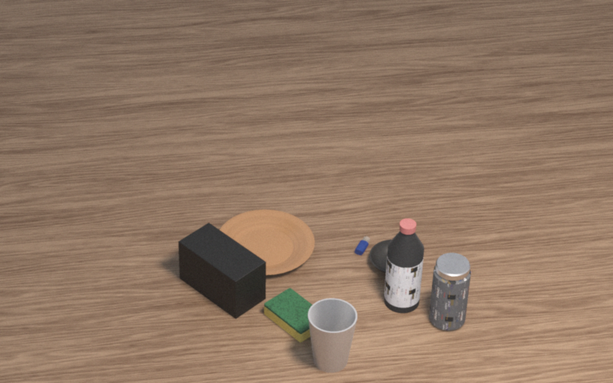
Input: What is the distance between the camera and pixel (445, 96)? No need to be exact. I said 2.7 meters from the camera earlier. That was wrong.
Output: about 3.5 meters
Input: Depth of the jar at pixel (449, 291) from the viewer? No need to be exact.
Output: about 2.9 meters
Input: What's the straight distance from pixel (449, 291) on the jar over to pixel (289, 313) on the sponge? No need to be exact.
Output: about 0.3 meters
